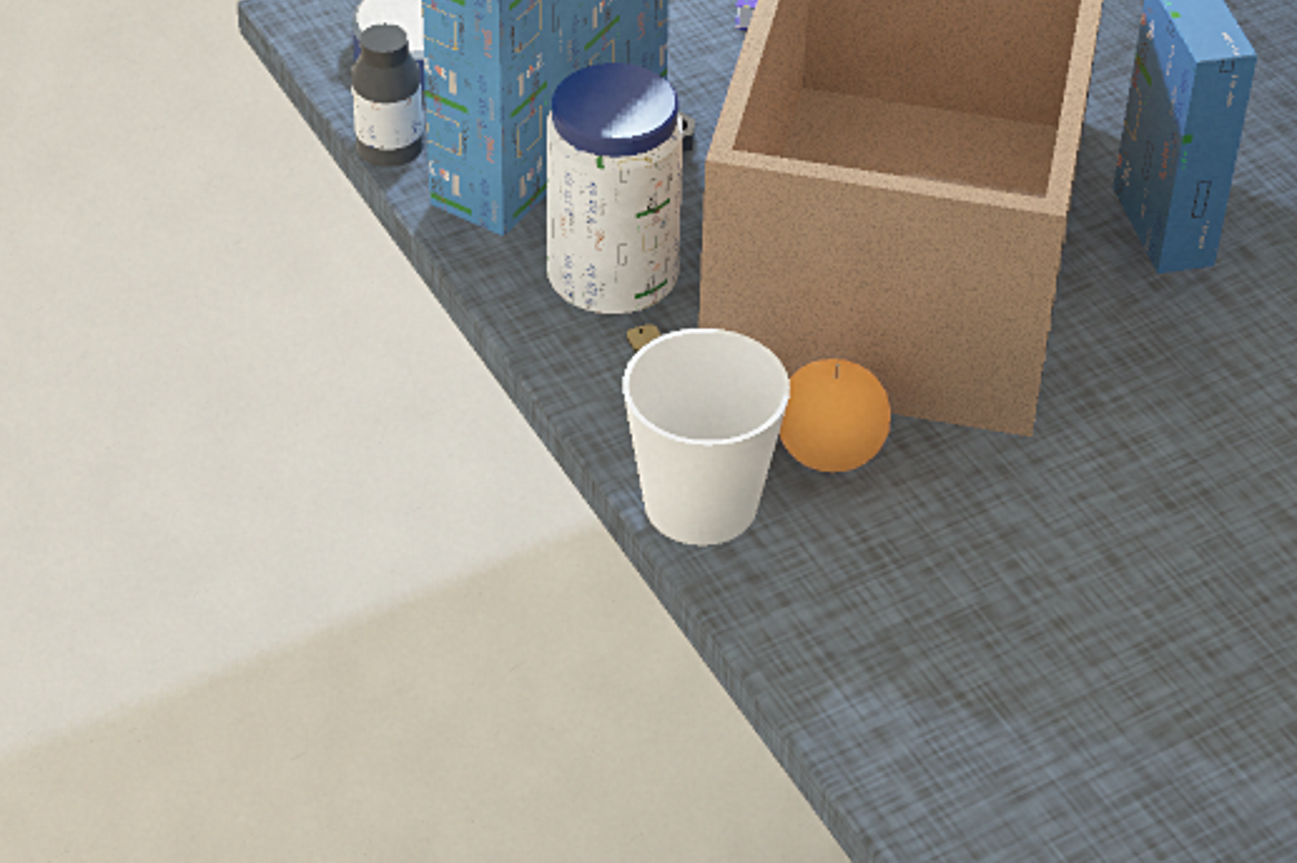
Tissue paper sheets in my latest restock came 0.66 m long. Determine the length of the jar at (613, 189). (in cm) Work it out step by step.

Depth ~ 167.5 cm
Opposite edges: (614, 63), (614, 312)
Span in pixels = 312 - 63 = 249 px
Focal length ~ 2810 px
True span = depth * span in pixels / focal length = 167.5 * 249 / 2810 = 14.8 cm
